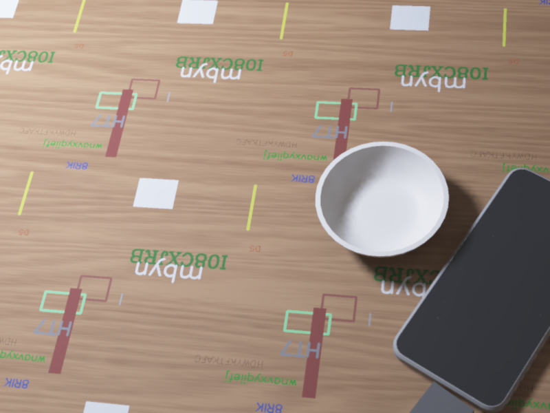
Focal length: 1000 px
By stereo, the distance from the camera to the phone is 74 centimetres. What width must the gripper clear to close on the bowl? 10 centimetres
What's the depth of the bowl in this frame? 80 centimetres
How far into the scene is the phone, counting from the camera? 74 centimetres
